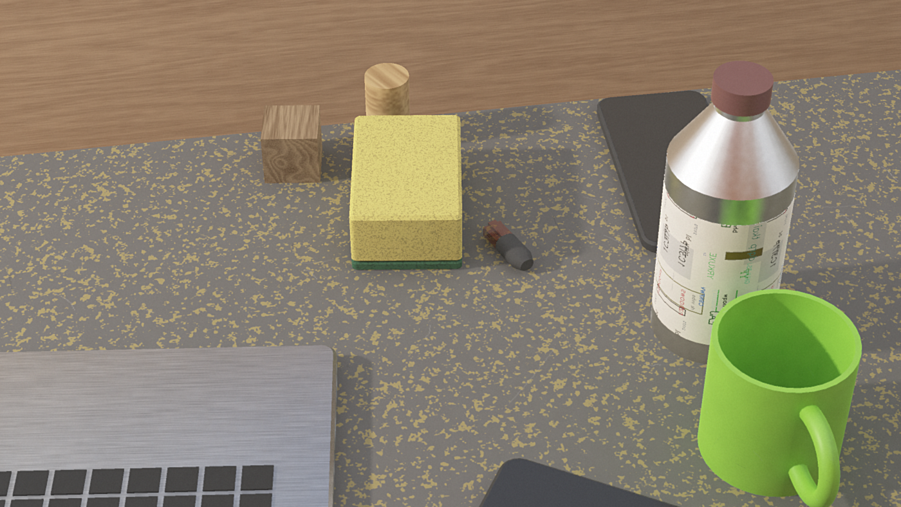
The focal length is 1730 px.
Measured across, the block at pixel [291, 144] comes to 3.7 centimeters.
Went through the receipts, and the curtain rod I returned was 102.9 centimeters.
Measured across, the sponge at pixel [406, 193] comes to 6.4 centimeters.
